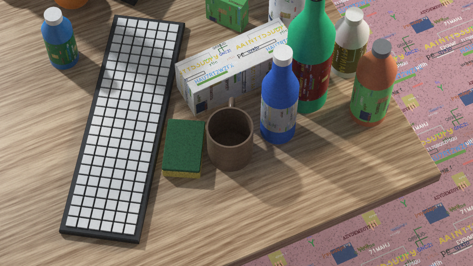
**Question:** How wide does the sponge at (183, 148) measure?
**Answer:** 0.06 metres.

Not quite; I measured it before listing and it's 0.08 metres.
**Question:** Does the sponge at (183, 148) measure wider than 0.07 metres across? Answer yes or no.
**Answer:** Yes.

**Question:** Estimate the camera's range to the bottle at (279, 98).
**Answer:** 1.91 metres.

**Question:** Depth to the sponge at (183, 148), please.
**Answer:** 2.02 metres.

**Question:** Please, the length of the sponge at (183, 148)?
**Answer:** 0.12 metres.

